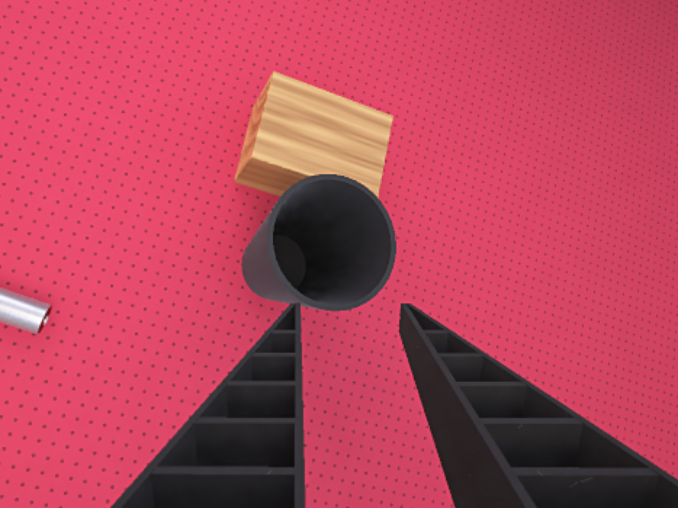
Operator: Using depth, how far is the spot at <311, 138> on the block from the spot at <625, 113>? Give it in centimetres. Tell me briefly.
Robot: Around 35.8 cm, point to point.
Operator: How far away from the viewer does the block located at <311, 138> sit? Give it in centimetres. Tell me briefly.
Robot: Maybe 31.6 cm.
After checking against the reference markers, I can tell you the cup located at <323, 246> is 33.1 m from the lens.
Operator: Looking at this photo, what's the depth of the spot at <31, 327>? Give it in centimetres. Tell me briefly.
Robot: 27.6 cm or so.
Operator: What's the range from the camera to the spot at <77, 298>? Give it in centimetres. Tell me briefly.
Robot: Estimated at 30.2 cm.
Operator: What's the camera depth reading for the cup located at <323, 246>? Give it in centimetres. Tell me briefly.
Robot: That 33.1 m doesn't fit this picture. I'd estimate 33.1 cm.
